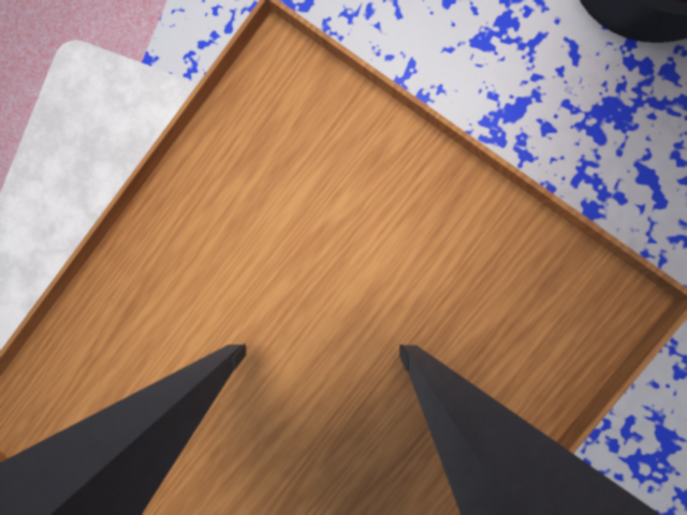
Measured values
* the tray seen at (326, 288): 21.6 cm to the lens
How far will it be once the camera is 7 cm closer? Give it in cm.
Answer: 14.6
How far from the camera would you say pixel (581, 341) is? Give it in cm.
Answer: 20
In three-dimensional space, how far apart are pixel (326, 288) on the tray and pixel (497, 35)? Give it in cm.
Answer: 21.9
